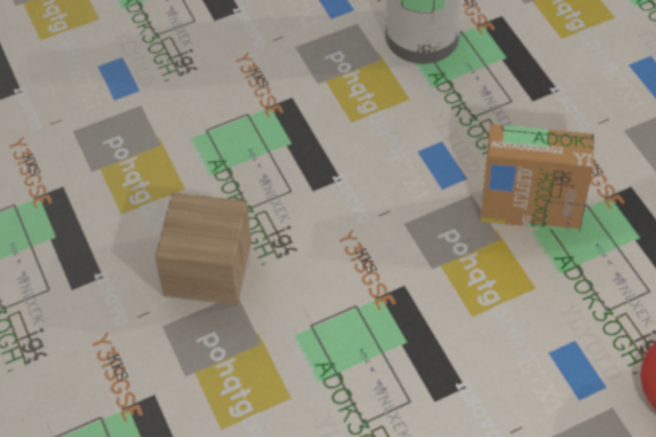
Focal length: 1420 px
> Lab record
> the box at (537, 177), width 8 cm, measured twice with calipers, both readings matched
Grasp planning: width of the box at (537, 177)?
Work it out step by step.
Physical size ≈ 8.0 cm, as given
So the width is 8.0 cm.
